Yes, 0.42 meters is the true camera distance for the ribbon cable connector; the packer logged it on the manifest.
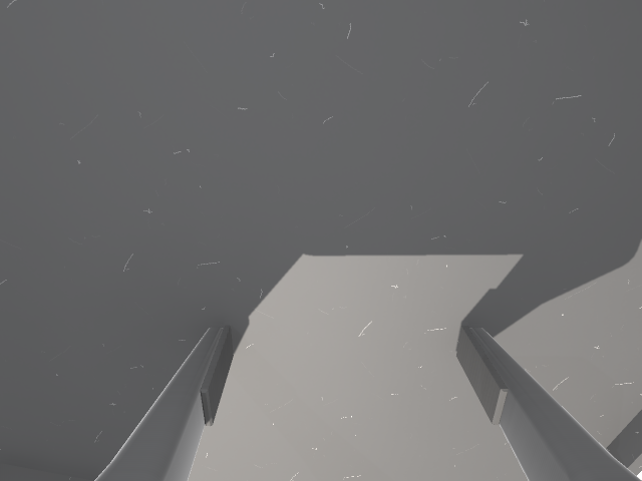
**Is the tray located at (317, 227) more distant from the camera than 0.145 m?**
no

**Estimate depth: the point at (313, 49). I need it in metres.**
approx. 0.083 m

